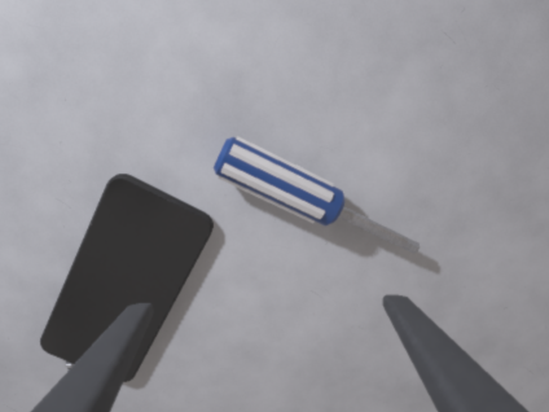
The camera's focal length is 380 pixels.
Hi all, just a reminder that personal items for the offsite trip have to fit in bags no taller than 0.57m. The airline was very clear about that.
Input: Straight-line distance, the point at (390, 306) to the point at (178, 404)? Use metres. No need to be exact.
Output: 0.25
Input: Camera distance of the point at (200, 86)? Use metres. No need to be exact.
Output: 0.22
